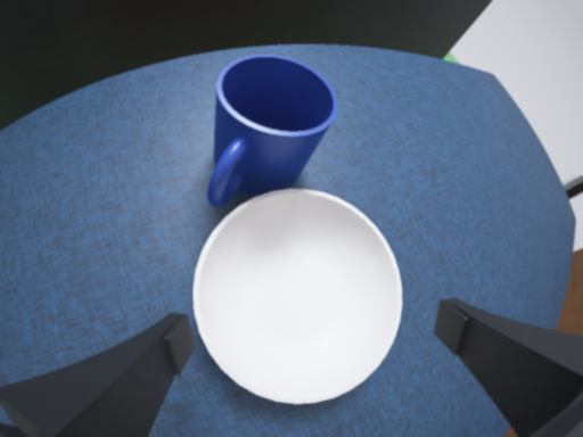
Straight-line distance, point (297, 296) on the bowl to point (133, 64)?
53.3 cm.
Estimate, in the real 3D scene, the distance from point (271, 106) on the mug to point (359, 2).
54.8 cm.
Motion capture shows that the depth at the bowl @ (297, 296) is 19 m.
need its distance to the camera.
I think there's been a mix-up: it looks like 18.6 cm, not 19 m.
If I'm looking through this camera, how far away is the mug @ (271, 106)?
21.5 cm.
